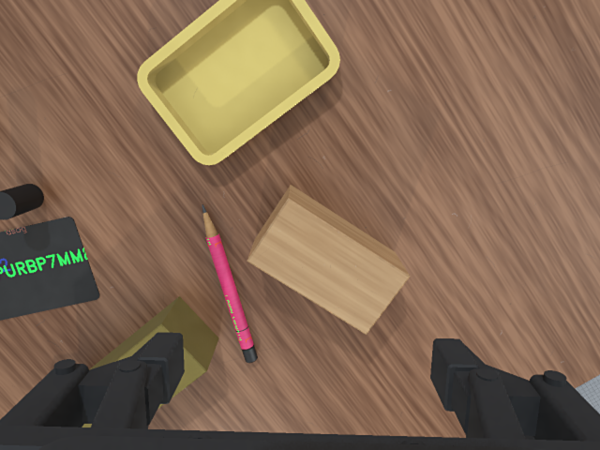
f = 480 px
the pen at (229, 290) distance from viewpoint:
0.287 m
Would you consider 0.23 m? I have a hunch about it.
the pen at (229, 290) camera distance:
0.287 m
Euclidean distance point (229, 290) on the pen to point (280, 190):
0.067 m
